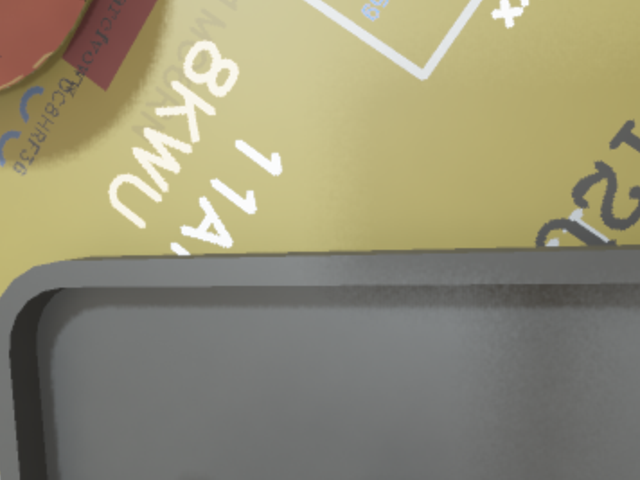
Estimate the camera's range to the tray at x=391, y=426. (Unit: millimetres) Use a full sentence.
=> In camera coordinates, the tray at x=391, y=426 has a depth of 147 millimeters.
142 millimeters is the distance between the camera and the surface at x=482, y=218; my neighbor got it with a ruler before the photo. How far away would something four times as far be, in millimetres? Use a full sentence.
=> That comes to 568 millimeters.
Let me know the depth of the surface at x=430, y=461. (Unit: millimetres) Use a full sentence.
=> The camera is separated from the surface at x=430, y=461 by 145 millimeters.
